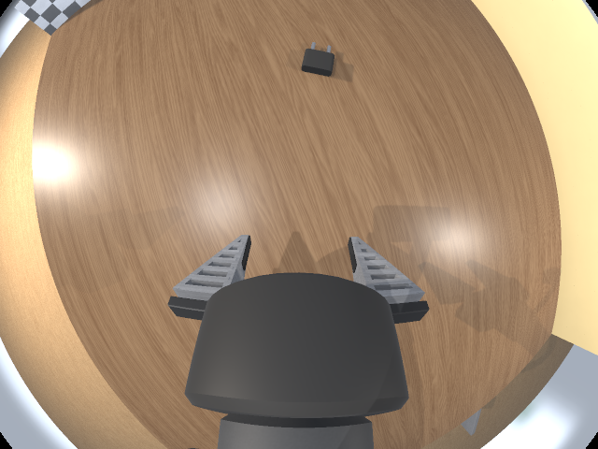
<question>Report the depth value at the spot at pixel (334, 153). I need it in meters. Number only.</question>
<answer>0.23</answer>
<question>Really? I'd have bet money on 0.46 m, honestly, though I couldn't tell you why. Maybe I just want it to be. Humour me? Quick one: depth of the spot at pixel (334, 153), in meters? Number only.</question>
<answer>0.23</answer>
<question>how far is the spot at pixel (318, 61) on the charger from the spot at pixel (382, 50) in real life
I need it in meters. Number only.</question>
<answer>0.1</answer>
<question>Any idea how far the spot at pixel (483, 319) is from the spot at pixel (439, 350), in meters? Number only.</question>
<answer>0.1</answer>
